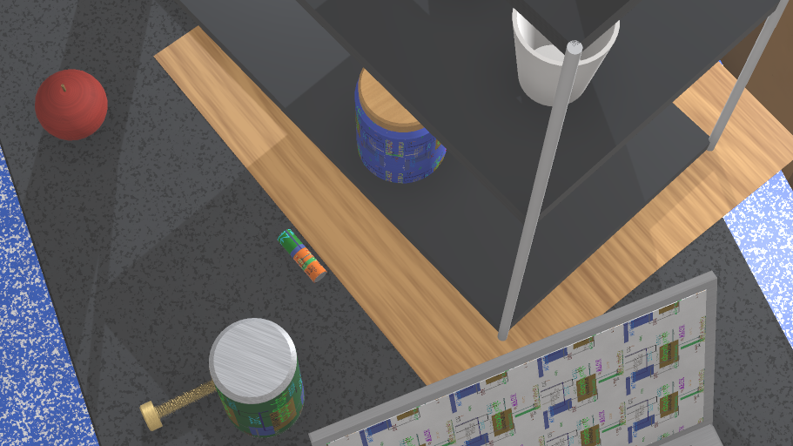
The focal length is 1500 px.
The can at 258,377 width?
Approx. 62 millimeters
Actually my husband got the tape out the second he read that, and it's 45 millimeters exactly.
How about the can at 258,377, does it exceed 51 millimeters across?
No
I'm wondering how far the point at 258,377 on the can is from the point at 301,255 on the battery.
Approx. 125 millimeters
